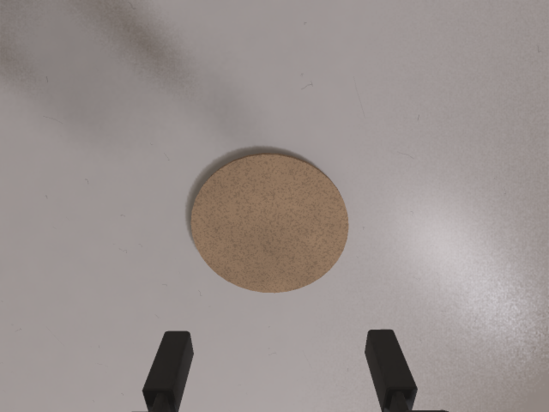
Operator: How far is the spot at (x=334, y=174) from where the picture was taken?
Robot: 7.9 inches
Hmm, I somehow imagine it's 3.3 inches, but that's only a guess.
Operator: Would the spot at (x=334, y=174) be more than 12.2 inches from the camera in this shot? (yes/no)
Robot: No
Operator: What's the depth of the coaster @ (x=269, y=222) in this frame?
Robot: 8.4 inches
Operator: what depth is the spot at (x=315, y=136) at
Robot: 7.5 inches
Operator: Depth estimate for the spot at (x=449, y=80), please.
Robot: 6.9 inches
